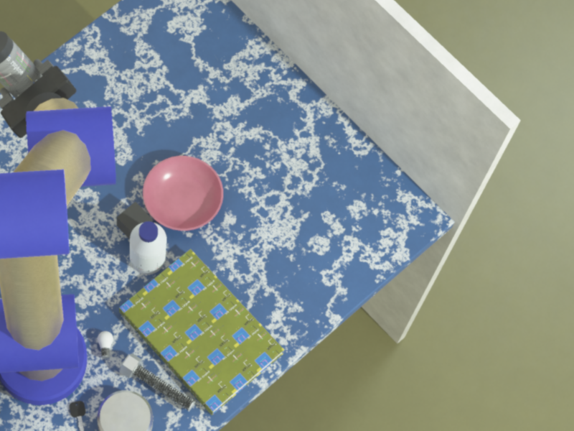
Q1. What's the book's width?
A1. 0.15 m

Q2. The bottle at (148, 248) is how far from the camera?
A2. 2.54 m

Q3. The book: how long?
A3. 0.22 m

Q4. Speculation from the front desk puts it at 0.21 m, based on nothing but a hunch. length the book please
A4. 0.22 m

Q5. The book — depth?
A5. 2.56 m

